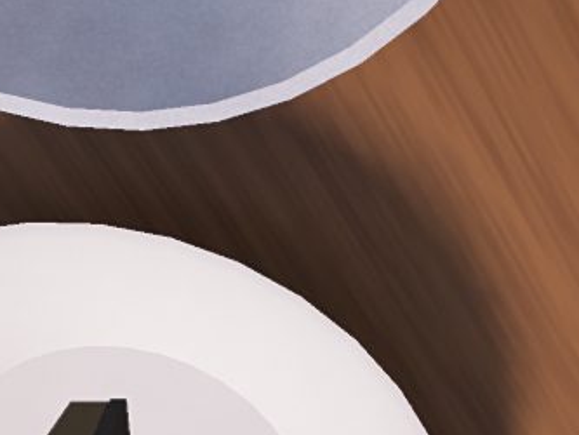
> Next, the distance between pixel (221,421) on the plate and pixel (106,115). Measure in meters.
0.075
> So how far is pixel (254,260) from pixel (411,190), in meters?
0.035
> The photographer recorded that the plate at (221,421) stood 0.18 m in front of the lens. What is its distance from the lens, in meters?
0.18
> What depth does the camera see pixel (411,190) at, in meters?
0.162
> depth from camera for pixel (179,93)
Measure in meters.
0.138
